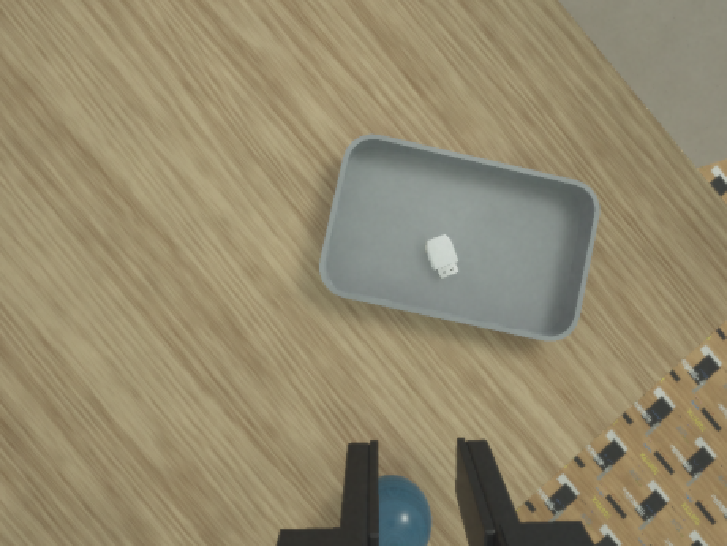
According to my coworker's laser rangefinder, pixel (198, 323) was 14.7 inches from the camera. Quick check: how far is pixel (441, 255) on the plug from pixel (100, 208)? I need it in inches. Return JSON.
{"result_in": 11.2}
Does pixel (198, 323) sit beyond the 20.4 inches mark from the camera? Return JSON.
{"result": false}
